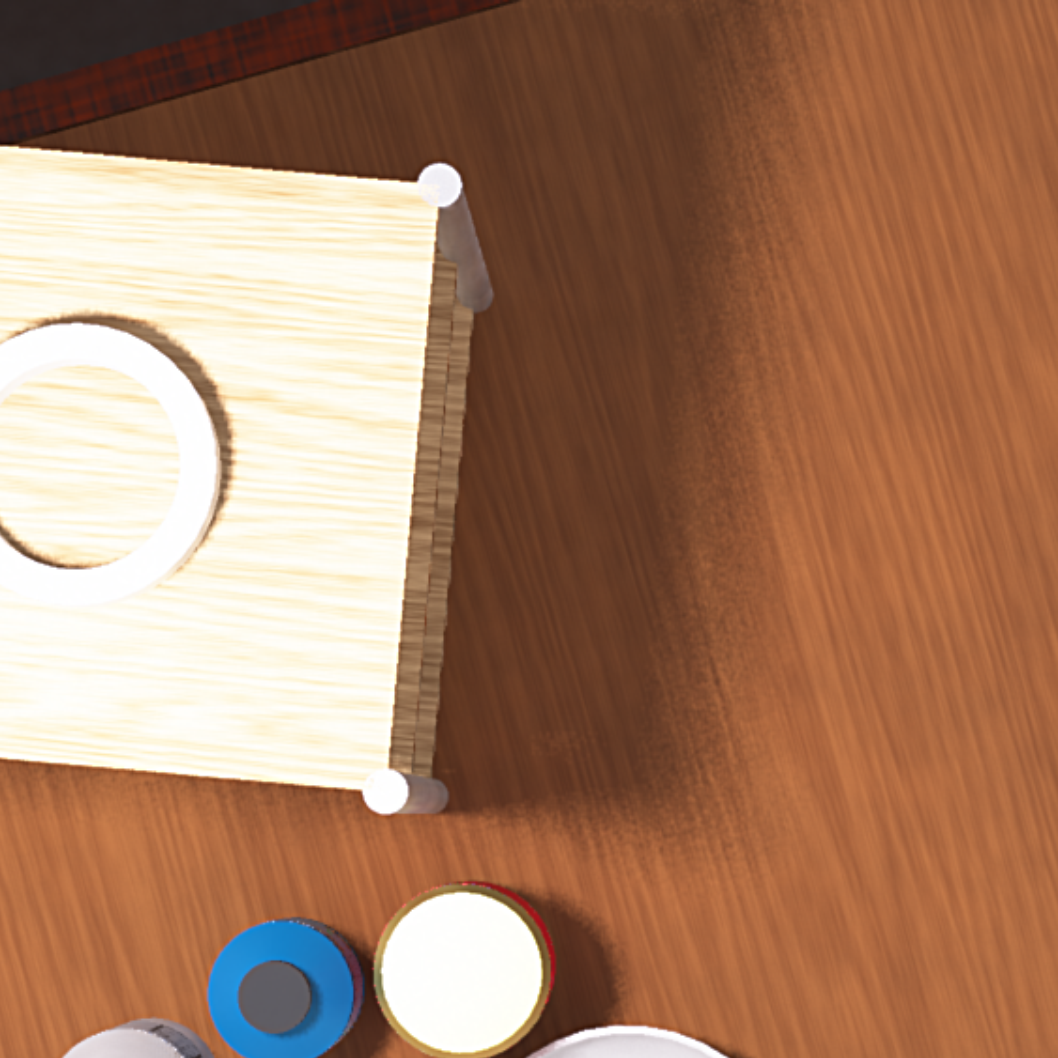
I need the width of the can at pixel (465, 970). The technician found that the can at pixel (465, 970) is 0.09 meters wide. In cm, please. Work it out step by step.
Physical size ≈ 9.0 cm (given)
There's nothing to calculate: the width is 9.0 cm.
